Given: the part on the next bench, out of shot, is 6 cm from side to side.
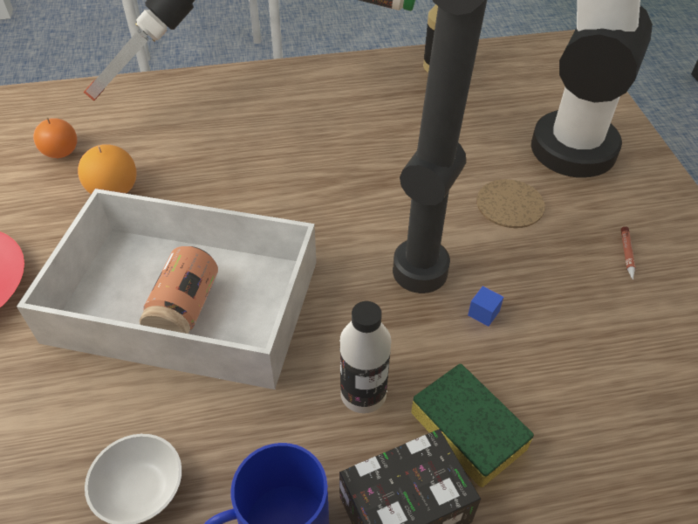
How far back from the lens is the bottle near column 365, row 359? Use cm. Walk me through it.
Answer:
Actual size ≈ 5.1 cm
Edges: (340, 357), (389, 357)
Size in the image = 389 - 340 = 49 px
Focal length ≈ 680 px
Depth = focal length * actual size / size in the image = 680 * 5.1 / 49 = 70.8 cm
